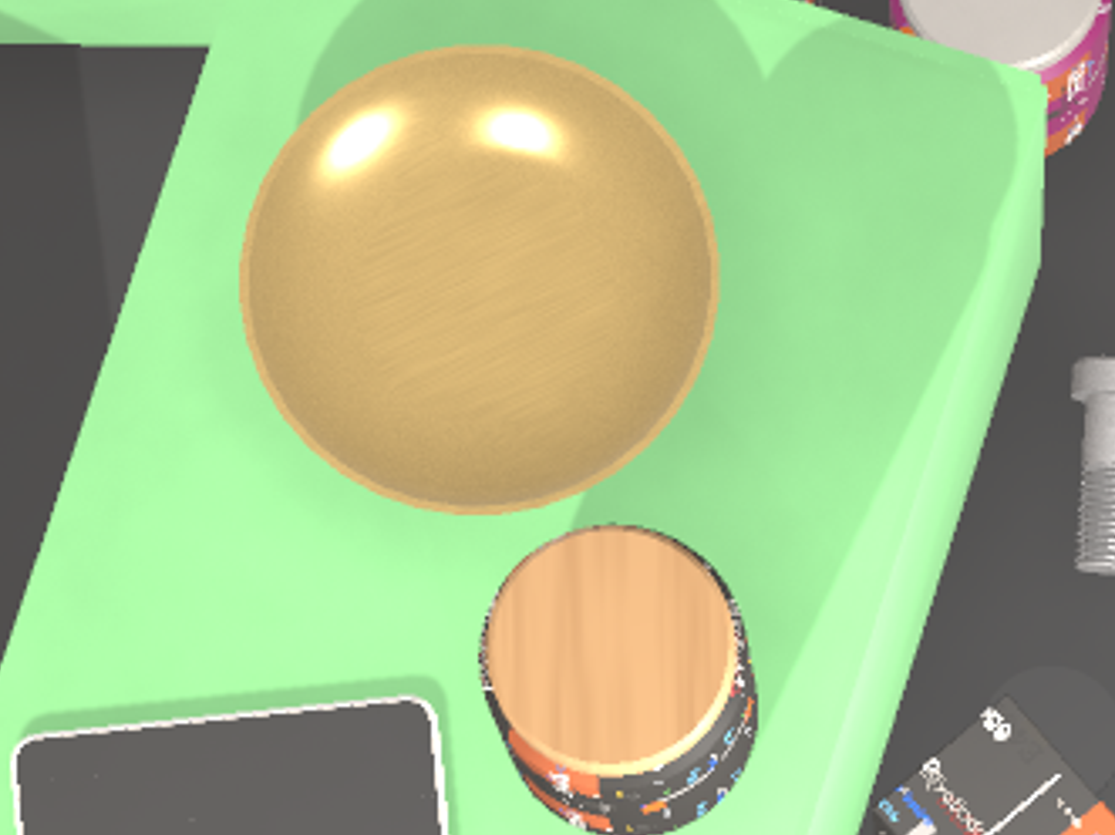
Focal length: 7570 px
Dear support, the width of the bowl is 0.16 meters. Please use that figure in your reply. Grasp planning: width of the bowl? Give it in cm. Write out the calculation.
Real size ≈ 16.0 cm, as given
No estimate is needed, so the answer is 16.0 cm.
